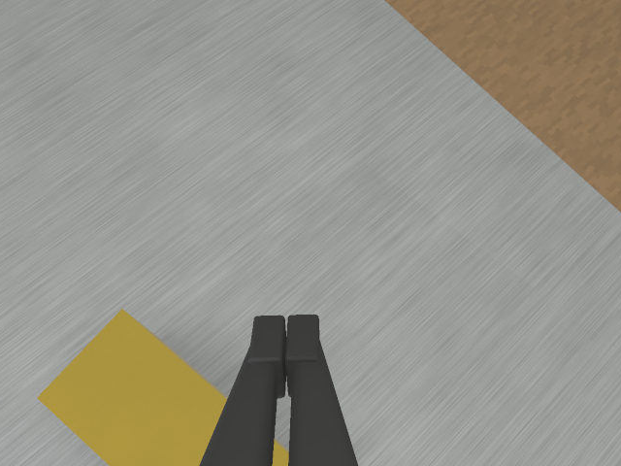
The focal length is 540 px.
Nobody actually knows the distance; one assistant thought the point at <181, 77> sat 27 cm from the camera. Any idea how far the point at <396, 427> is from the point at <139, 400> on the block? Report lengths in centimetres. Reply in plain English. I get 13.8 cm.
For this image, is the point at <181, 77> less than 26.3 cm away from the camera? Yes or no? No.
